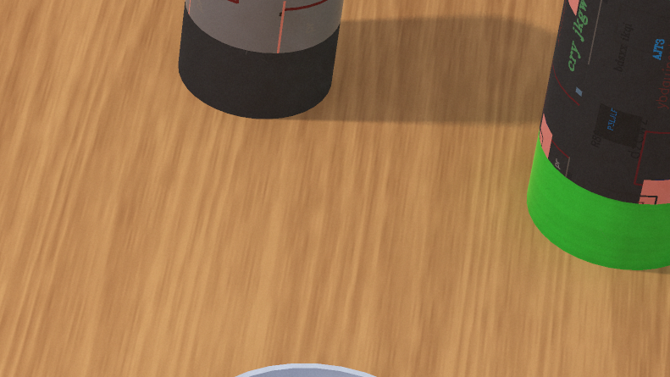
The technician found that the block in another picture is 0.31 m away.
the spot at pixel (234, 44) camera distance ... 1.61 m
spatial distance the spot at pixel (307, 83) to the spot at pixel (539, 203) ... 0.13 m
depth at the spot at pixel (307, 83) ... 1.63 m
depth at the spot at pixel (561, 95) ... 1.55 m
